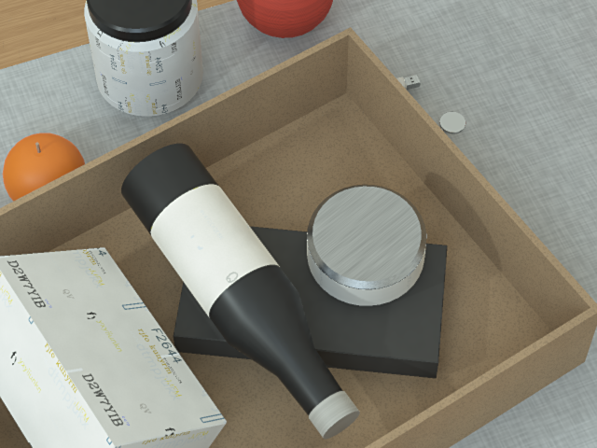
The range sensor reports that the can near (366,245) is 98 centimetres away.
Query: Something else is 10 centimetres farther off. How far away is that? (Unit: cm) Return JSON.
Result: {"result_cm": 108}
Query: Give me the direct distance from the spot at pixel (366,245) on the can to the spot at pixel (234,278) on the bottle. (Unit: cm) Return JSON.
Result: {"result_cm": 9.5}
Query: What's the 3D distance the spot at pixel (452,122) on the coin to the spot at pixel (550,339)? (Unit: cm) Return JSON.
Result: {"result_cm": 23.1}
